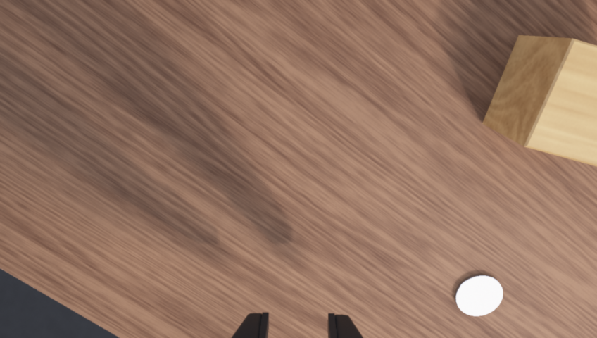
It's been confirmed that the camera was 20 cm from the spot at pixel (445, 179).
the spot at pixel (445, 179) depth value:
20 cm
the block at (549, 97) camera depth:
15 cm
